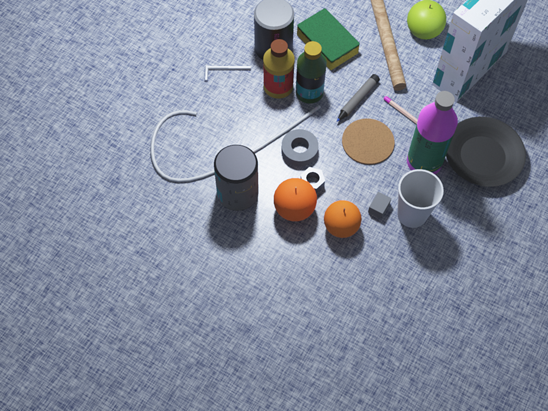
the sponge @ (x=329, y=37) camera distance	1.64 m.
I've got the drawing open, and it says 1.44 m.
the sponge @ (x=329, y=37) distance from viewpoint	1.44 m.
